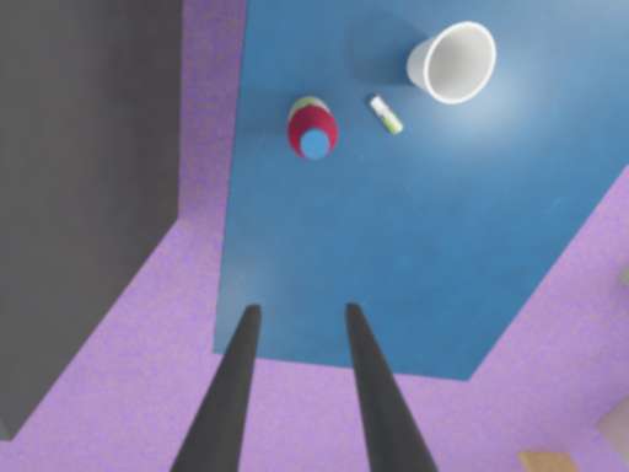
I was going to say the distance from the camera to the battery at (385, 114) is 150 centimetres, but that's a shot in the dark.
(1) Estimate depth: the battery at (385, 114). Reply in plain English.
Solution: That's 47.4 centimetres.
